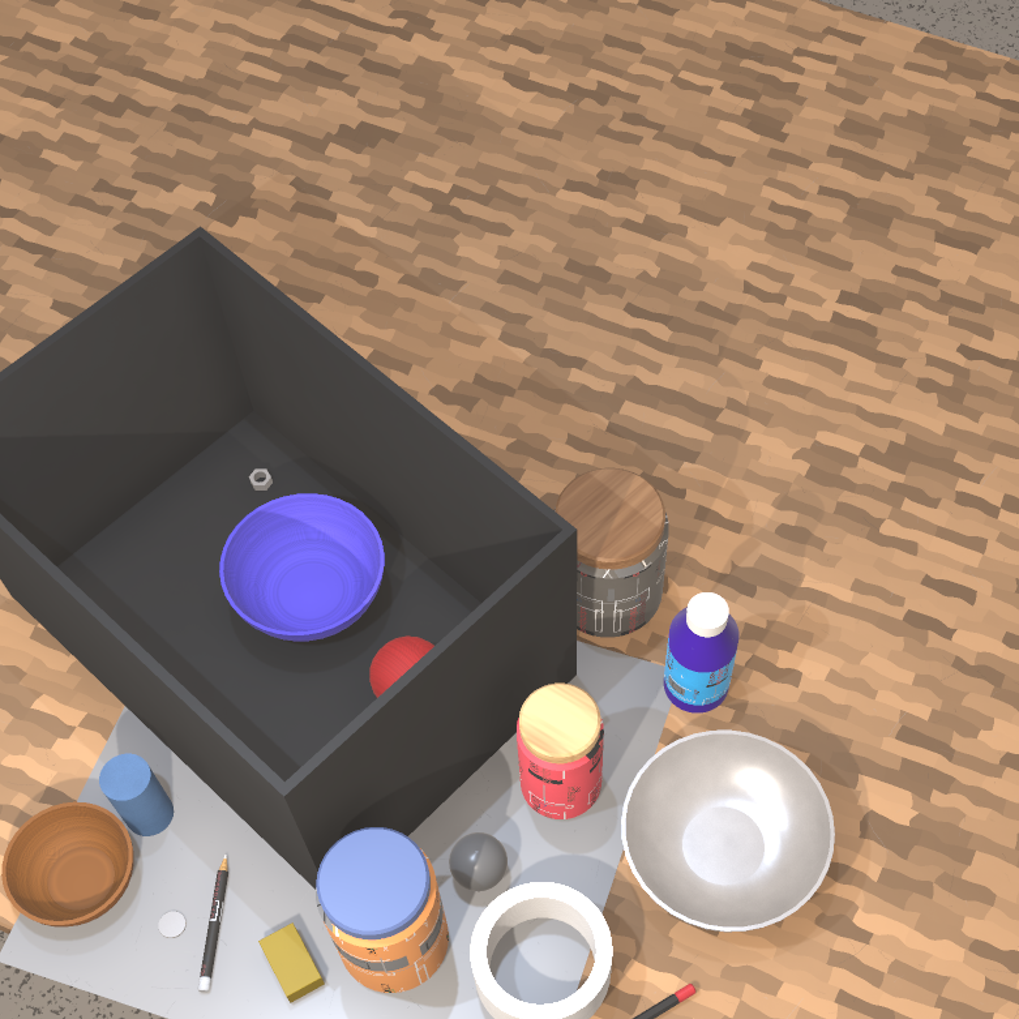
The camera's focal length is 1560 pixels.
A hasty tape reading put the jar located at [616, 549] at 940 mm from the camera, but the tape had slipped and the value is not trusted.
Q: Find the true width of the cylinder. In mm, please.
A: 34 mm
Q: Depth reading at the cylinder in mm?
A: I'd say 1102 mm.
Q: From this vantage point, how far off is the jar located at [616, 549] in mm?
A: Its depth is about 1143 mm.
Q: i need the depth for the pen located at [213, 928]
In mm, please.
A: I'd say 1126 mm.
